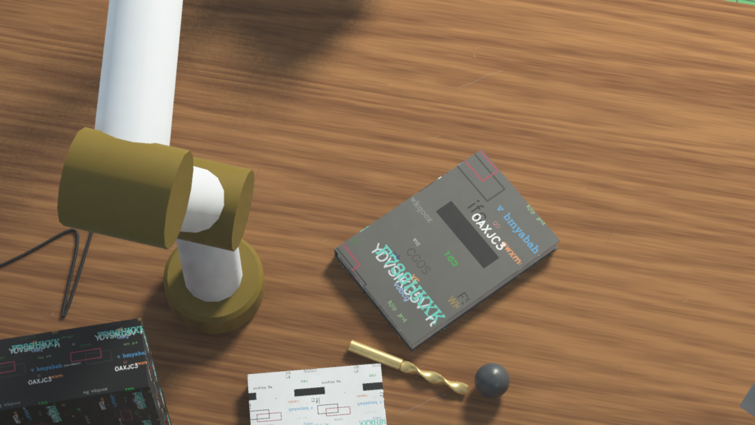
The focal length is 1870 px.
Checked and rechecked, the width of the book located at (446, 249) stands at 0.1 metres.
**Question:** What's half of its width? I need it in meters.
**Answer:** 0.05 metres

